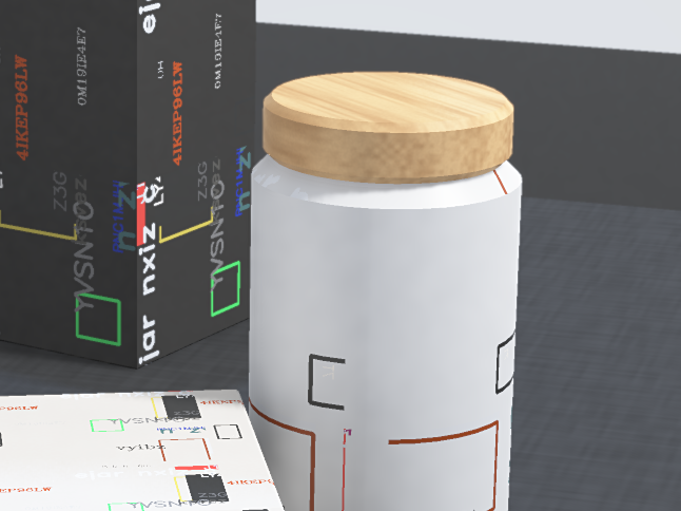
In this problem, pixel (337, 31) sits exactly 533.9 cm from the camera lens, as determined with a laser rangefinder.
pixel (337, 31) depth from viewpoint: 533.9 cm
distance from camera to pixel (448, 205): 66.6 cm
